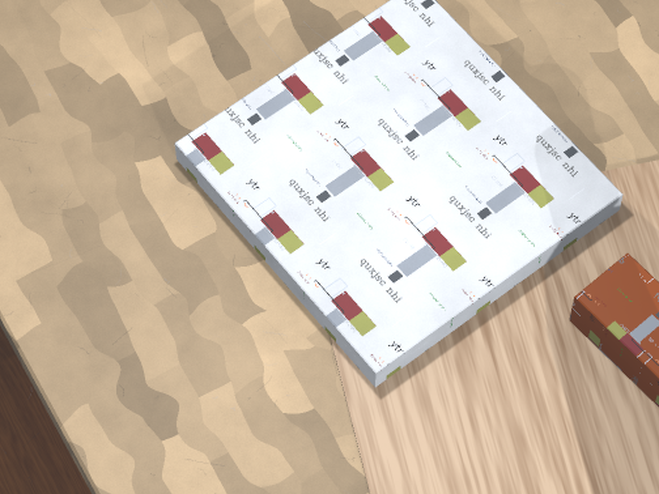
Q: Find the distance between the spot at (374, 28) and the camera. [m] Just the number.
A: 1.45
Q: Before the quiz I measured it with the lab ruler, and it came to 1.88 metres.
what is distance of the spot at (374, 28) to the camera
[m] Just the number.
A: 1.88
